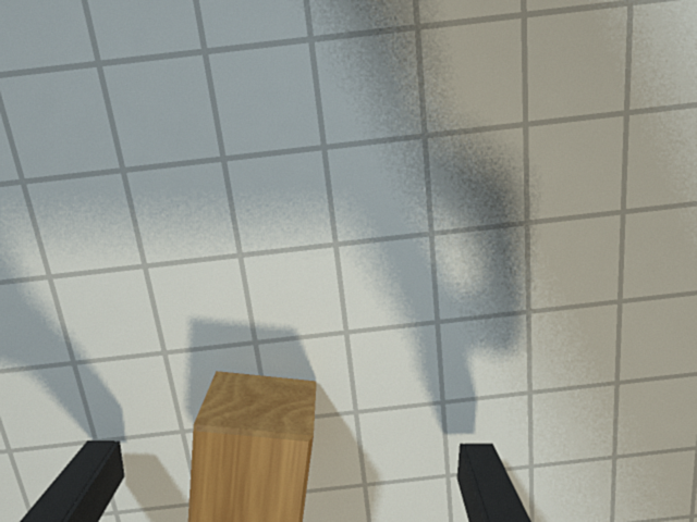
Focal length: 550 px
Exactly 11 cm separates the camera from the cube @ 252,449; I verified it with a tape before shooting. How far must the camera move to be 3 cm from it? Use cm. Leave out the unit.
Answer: 8
